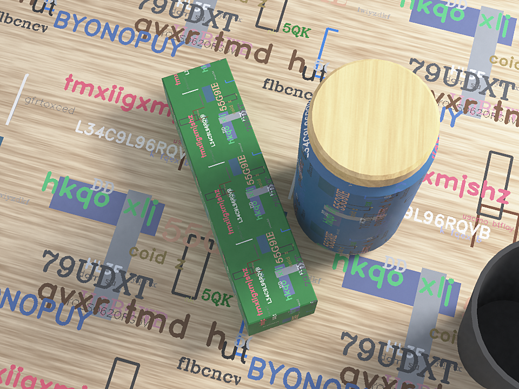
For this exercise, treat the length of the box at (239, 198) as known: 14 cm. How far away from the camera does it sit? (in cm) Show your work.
Physical size = 14.0 cm (given)
Endpoints: (195, 67), (284, 323)
Size in pixels = sqrt((284 - 195)^2 + (323 - 67)^2) = 271 px
Focal length ≈ 890 px
Depth = focal length * physical size / size in pixels = 890 * 14.0 / 271 = 46.0 cm
